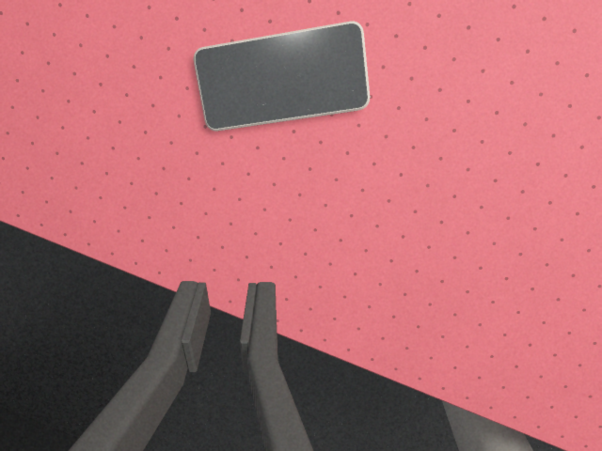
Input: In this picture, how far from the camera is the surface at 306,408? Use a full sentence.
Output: In camera coordinates, the surface at 306,408 has a depth of 139.7 cm.
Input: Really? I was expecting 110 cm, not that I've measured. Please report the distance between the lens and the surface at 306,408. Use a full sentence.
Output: Seen from the camera, the surface at 306,408 lies at a depth of 139.7 cm.
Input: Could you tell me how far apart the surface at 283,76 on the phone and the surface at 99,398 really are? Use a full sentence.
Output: The vector from the surface at 283,76 on the phone to the surface at 99,398 has a length of 152.1 cm.
